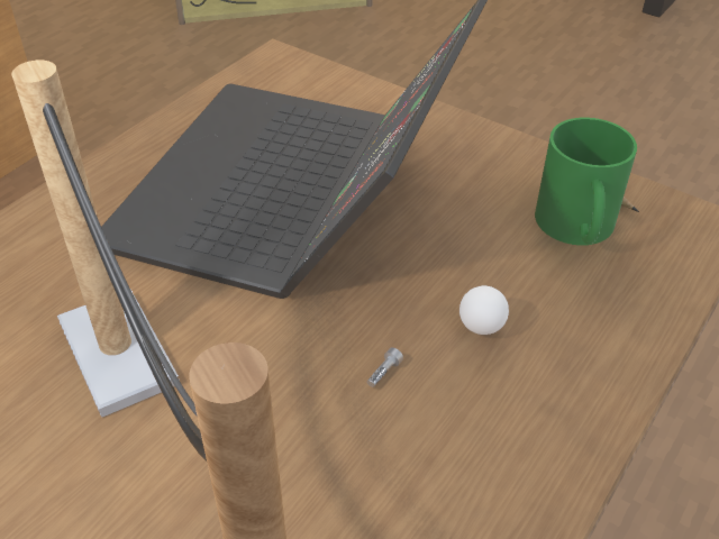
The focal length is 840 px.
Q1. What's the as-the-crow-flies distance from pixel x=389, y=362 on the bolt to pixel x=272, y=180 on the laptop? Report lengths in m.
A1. 0.272

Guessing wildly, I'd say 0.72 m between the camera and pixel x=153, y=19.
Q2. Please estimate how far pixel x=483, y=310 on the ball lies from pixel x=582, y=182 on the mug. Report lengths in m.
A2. 0.166

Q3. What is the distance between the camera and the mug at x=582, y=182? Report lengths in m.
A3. 0.779

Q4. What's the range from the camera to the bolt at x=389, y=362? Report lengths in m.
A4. 0.706

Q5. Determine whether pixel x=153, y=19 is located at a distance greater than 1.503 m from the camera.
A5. yep

